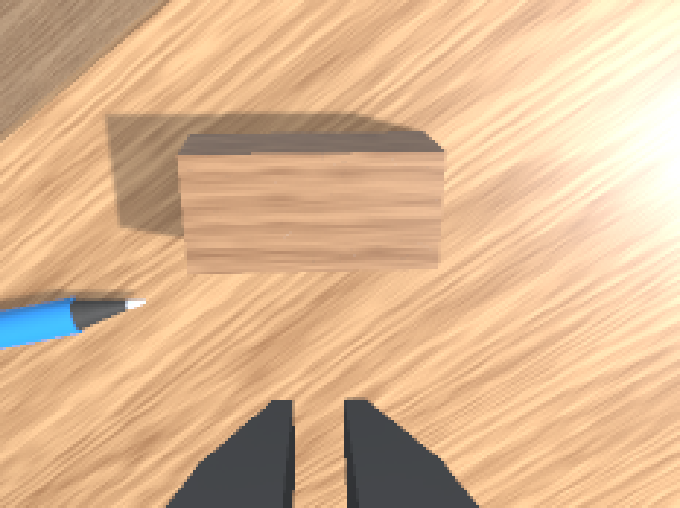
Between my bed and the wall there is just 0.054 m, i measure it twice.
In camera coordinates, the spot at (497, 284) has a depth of 0.232 m.
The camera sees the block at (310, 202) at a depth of 0.188 m.
